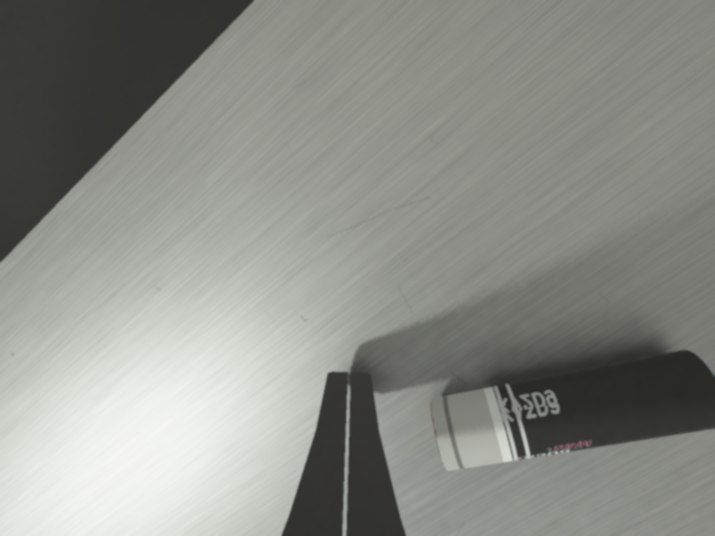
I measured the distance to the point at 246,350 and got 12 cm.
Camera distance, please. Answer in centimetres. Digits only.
12

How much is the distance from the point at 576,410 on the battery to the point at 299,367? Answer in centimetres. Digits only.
6.9

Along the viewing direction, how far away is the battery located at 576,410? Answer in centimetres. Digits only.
9

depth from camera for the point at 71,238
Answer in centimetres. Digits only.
12.6

